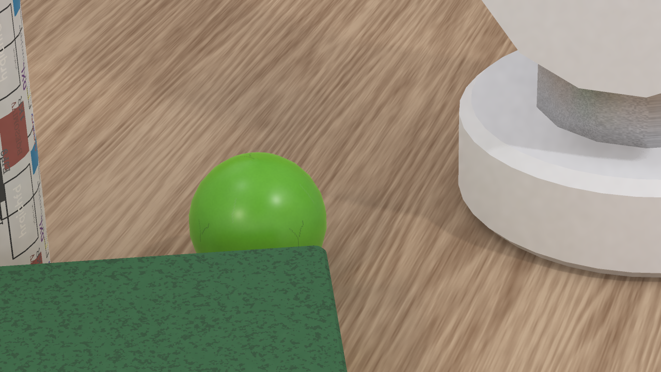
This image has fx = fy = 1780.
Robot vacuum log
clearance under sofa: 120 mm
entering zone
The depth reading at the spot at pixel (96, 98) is 690 mm.
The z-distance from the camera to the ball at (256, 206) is 535 mm.
